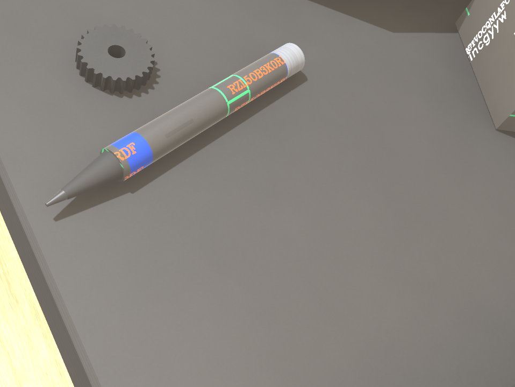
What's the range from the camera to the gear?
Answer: 243 mm
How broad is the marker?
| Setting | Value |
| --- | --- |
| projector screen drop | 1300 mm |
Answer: 13 mm
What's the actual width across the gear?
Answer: 29 mm
